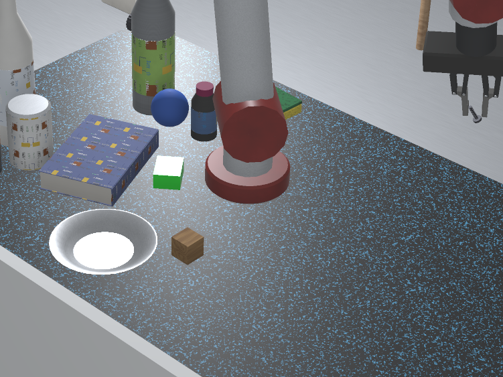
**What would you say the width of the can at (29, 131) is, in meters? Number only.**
0.07

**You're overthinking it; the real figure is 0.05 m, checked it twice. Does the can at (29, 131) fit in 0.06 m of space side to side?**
Yes.

